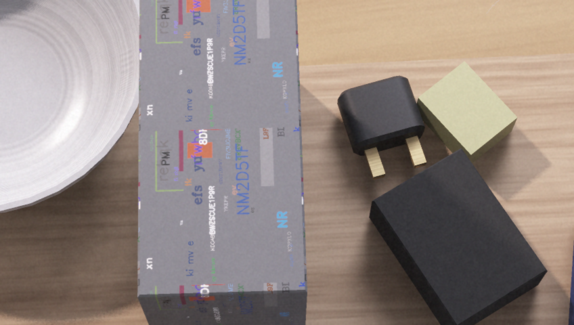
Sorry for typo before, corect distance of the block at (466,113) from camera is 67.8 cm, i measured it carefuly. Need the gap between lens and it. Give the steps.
Distance from the camera ≈ 67.8 cm (as stated)
There's nothing to calculate: the depth is 67.8 cm.
